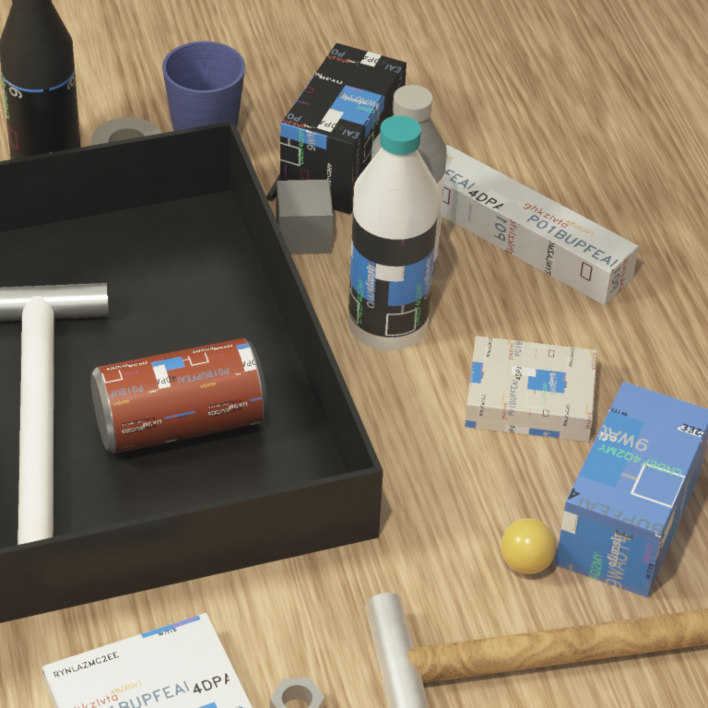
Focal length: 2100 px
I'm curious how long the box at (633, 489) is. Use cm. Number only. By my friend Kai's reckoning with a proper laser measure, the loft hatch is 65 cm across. 15
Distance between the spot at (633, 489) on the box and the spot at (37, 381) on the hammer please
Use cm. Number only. 46
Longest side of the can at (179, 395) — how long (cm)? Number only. 13
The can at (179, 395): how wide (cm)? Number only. 7
